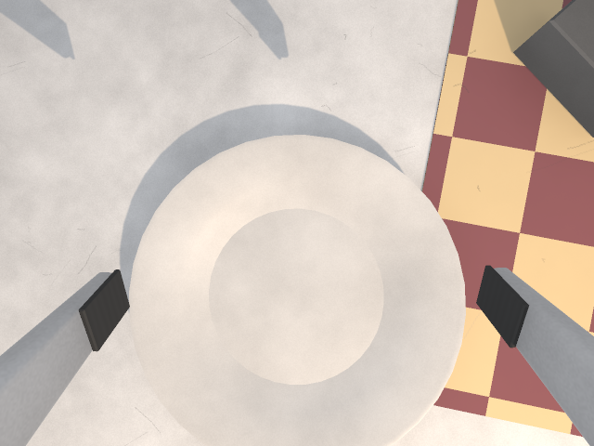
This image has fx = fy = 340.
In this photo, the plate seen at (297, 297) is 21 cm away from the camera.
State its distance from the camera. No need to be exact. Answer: 21 cm
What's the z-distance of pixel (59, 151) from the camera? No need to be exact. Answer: 22 cm
